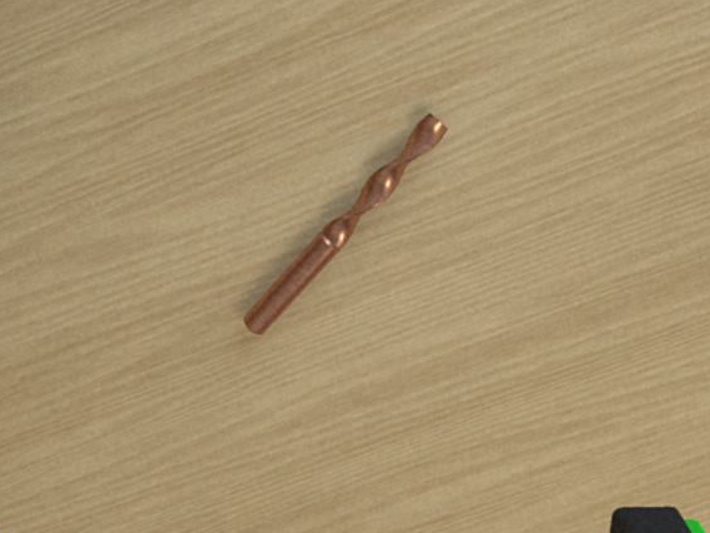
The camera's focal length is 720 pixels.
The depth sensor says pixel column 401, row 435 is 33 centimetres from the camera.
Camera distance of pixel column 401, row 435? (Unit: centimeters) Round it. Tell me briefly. According to the information above, 33 centimetres.
